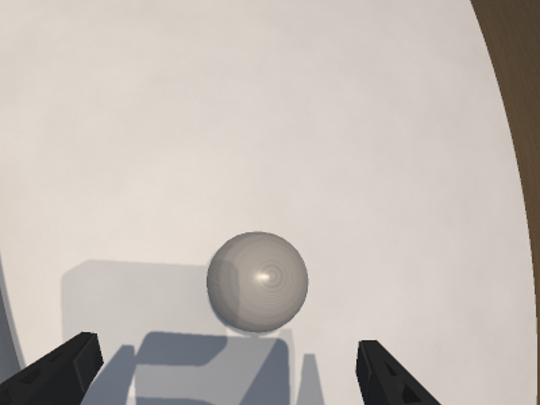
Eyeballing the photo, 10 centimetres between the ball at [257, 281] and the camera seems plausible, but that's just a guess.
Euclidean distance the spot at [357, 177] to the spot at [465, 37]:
18 centimetres.
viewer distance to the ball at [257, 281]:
13 centimetres.
